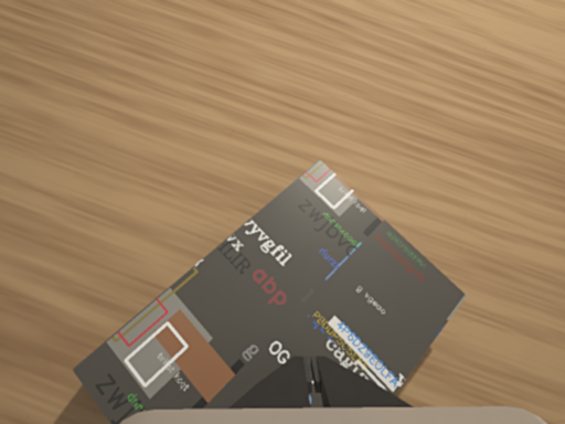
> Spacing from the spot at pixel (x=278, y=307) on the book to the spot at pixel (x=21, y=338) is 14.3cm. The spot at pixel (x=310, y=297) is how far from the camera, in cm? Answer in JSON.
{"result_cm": 17}
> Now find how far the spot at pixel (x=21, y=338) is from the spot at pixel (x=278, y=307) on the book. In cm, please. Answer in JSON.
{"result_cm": 14.3}
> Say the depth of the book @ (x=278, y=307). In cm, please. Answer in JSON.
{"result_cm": 16.7}
